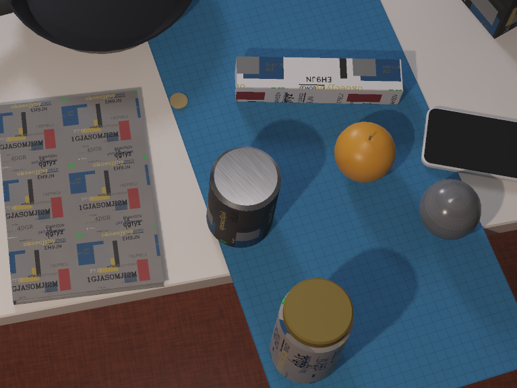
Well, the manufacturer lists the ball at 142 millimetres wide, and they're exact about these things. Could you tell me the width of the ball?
142 millimetres.

